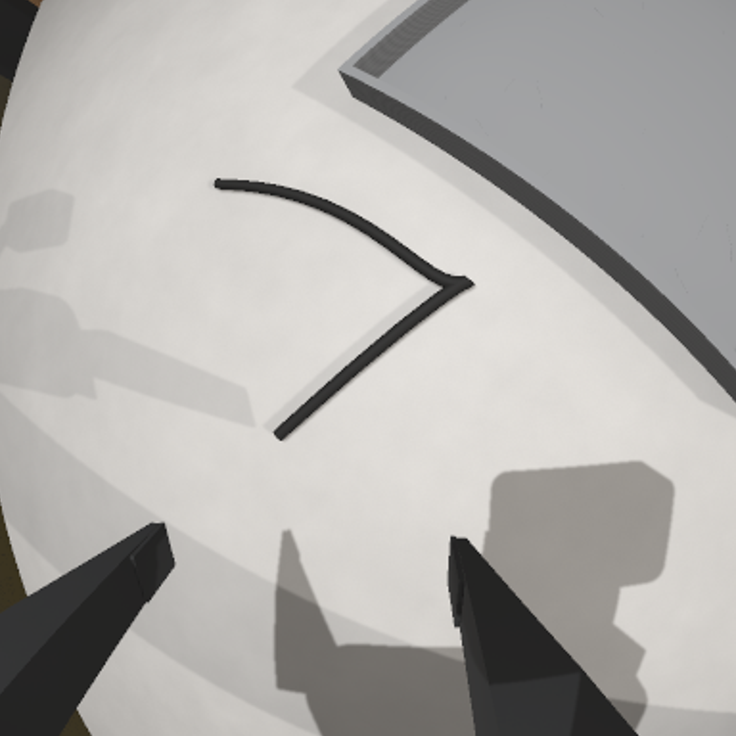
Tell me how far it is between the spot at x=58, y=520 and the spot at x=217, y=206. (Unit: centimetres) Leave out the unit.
24.6
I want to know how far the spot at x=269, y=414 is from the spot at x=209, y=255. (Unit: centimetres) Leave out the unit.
9.2
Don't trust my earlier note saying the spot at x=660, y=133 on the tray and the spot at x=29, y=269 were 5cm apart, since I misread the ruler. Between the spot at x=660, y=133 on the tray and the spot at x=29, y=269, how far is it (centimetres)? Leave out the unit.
43.1
